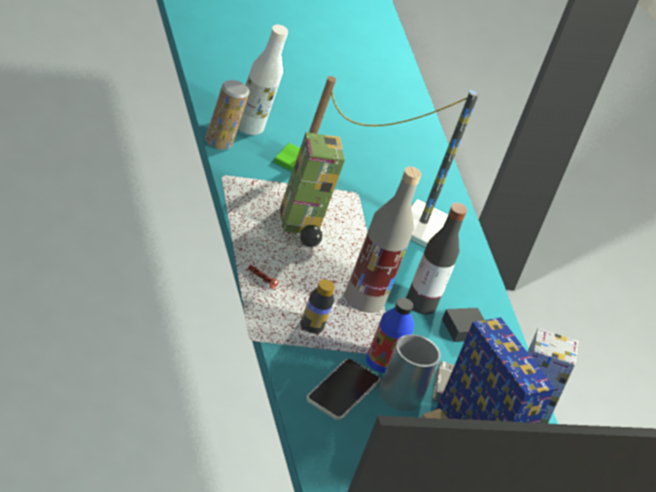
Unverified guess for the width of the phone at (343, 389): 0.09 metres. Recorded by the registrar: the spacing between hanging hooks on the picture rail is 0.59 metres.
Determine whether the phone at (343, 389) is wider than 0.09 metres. No.
